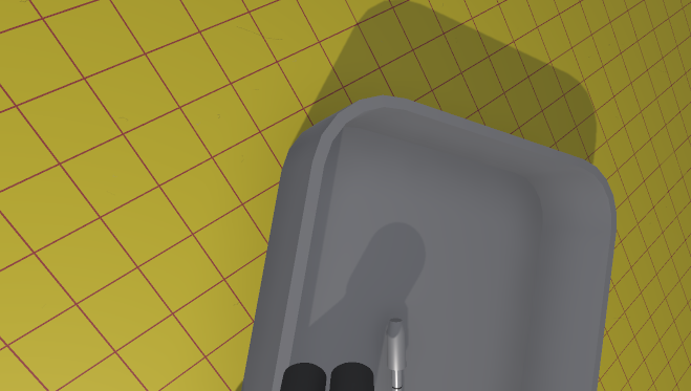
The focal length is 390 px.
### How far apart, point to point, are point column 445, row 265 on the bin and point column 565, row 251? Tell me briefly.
Straight line: 9.7 cm.

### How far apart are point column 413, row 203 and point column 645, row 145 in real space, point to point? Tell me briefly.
About 27.2 cm.

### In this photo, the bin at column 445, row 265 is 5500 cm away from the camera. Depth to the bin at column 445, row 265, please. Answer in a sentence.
Roughly 27.4 cm. The 5500 cm figure must have the wrong number or unit.

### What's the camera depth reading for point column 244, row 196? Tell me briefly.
Roughly 22.6 cm.

